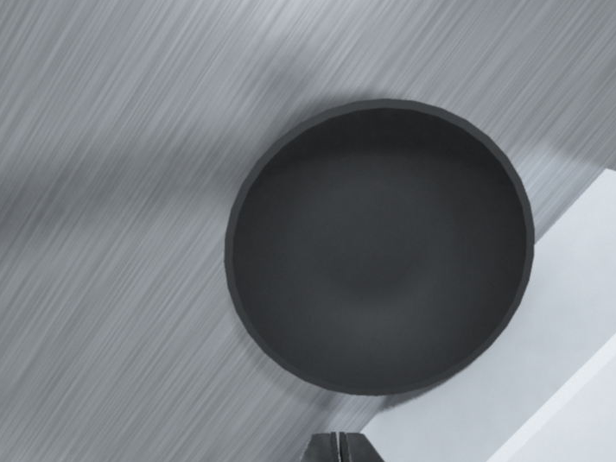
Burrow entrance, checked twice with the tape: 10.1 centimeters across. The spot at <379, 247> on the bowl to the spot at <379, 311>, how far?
2.8 centimeters

